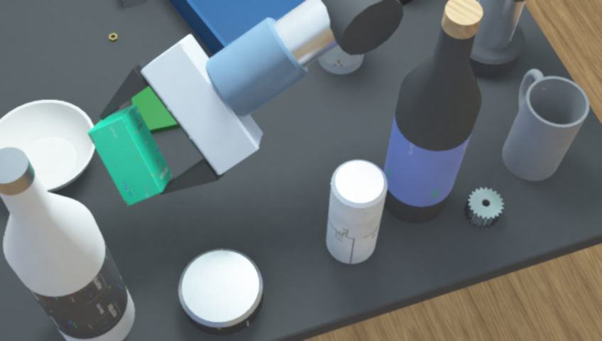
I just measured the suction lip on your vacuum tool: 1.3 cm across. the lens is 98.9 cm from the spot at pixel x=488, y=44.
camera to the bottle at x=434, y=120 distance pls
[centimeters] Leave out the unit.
73.8

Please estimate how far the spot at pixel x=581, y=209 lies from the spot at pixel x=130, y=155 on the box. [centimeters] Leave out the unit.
52.1

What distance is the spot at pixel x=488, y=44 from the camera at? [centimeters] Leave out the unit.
98.9

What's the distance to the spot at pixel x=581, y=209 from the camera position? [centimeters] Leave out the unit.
92.3

